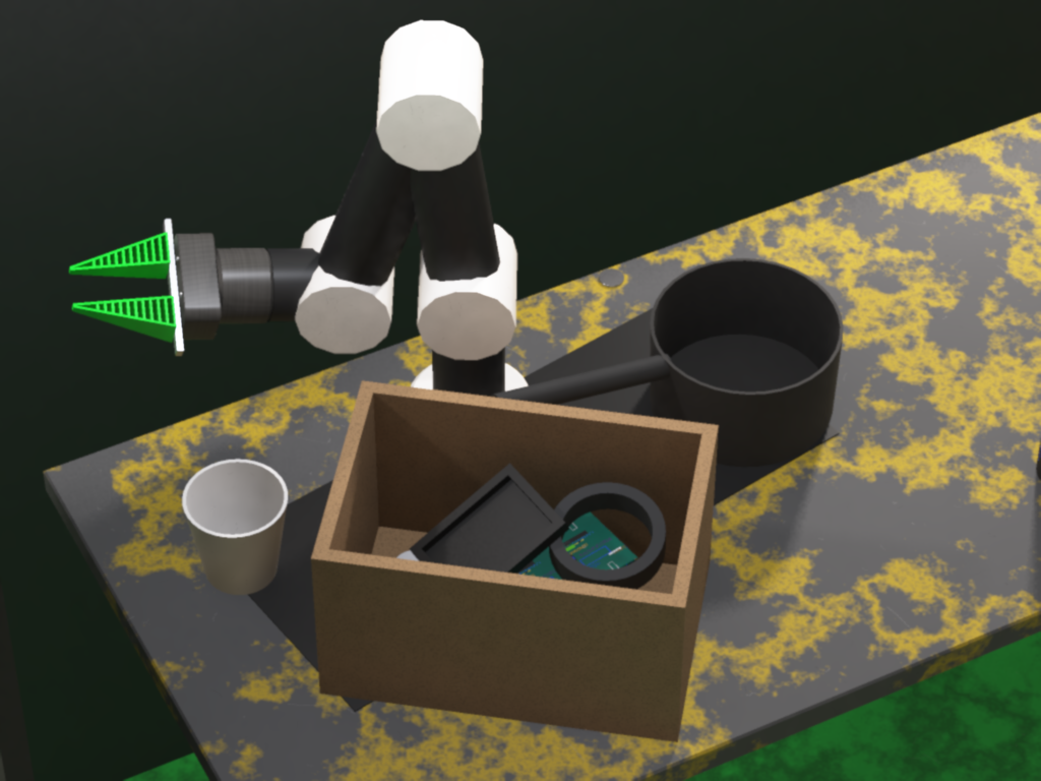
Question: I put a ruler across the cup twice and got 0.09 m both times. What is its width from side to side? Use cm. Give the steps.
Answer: Real size ≈ 9.0 cm (your figure)
Answer: 9.0 cm
